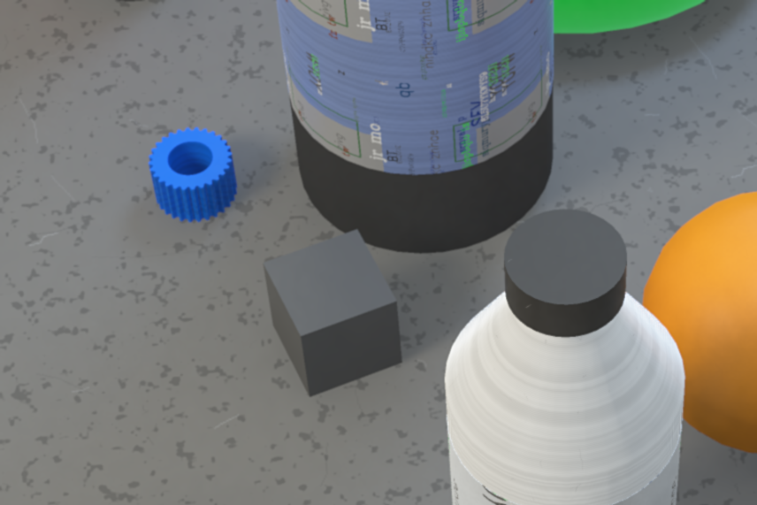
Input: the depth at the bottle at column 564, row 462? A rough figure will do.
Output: 59 centimetres
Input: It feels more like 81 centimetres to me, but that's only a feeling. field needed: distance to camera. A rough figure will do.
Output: 59 centimetres
